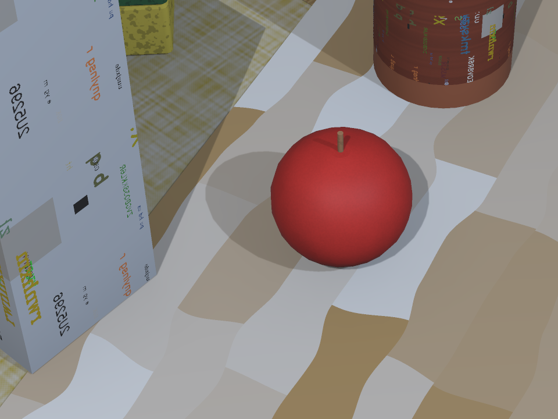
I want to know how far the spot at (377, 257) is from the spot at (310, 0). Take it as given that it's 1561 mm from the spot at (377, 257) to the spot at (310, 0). 1561 mm
